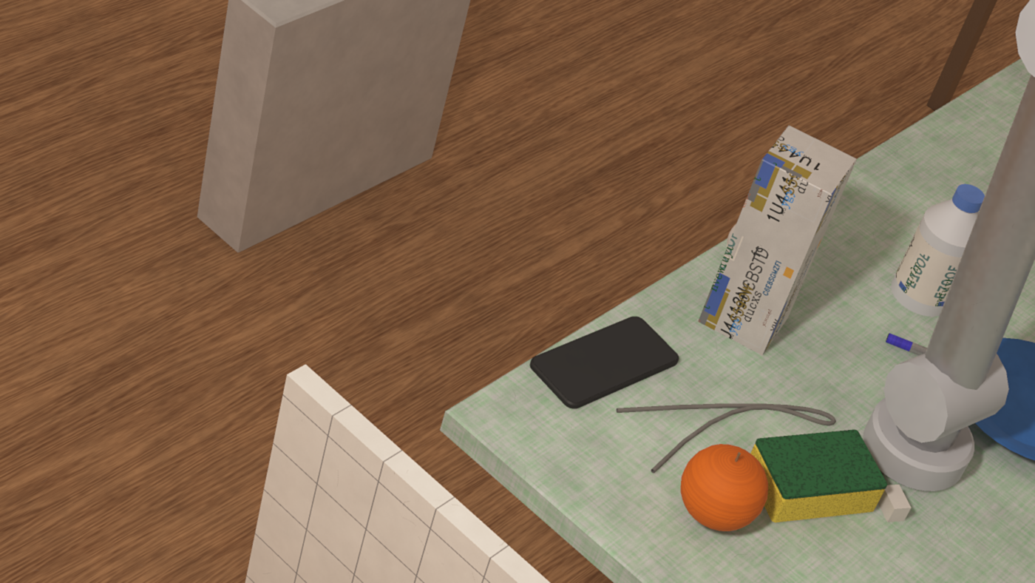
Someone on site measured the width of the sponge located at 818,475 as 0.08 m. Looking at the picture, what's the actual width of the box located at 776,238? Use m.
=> 0.08
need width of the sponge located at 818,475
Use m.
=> 0.08
